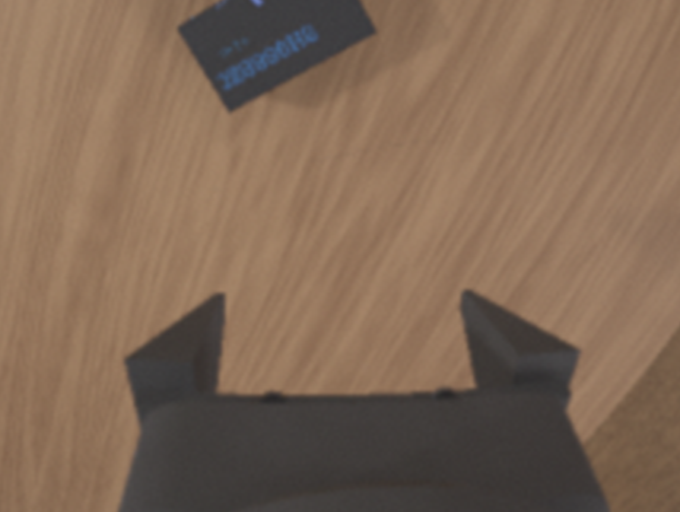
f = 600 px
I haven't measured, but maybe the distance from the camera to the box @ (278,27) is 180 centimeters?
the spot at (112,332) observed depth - 37.2 centimeters
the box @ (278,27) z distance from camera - 24.3 centimeters
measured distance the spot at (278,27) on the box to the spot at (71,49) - 12.1 centimeters
